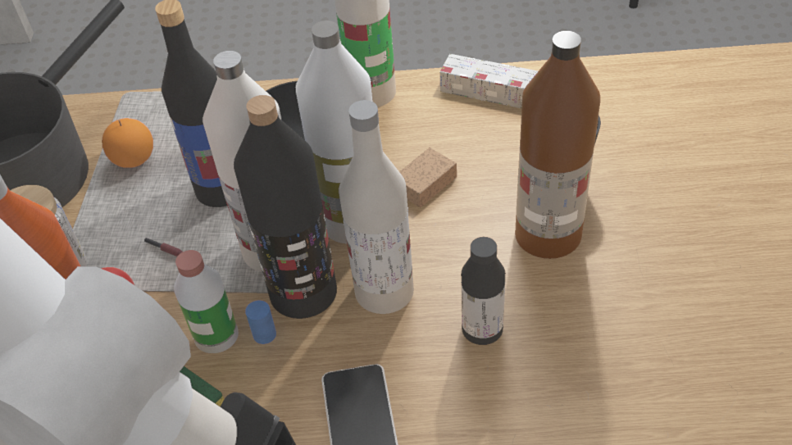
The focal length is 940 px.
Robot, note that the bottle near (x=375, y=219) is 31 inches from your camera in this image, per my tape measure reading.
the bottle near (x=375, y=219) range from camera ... 31 inches
